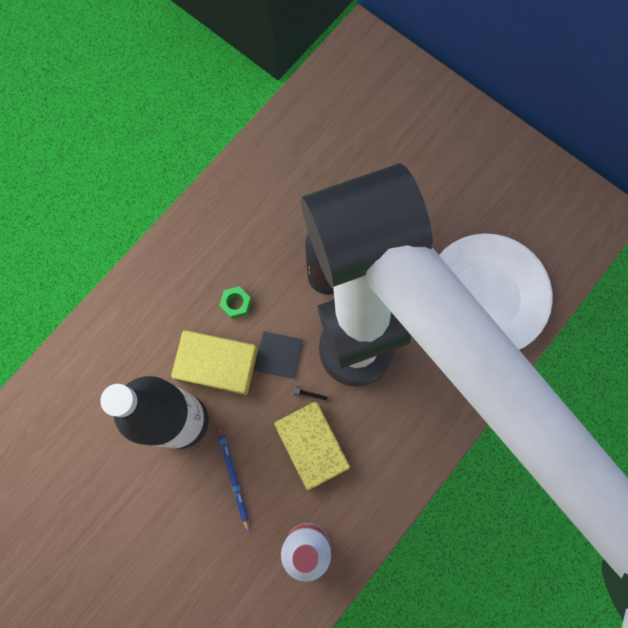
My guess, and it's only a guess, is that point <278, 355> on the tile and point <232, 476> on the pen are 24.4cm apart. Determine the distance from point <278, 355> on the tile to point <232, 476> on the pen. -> 17.6cm
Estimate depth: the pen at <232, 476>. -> 90cm
